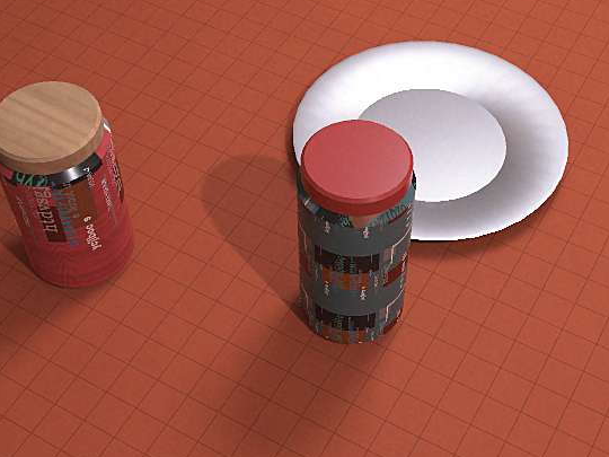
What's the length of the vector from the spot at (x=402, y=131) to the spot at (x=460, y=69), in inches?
approximately 3.1 inches
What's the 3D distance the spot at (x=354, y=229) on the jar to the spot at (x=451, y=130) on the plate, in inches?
approximately 9.6 inches
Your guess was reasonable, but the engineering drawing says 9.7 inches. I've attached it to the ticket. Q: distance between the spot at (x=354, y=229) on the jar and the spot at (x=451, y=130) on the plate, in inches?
9.7 inches
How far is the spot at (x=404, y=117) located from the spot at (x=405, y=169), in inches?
approximately 9.3 inches
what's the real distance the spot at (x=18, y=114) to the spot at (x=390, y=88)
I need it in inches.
approximately 12.5 inches
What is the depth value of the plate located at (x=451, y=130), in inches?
approximately 31.8 inches
